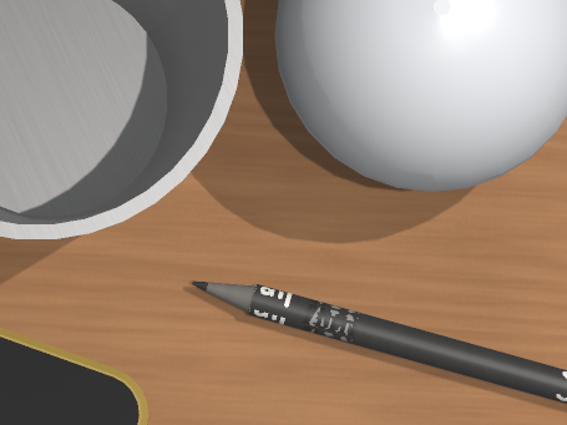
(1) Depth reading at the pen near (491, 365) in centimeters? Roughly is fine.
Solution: about 100 cm
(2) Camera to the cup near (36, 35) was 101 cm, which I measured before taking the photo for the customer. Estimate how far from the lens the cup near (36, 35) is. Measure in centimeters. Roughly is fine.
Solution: 101 cm
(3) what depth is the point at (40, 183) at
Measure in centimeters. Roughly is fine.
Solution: about 101 cm
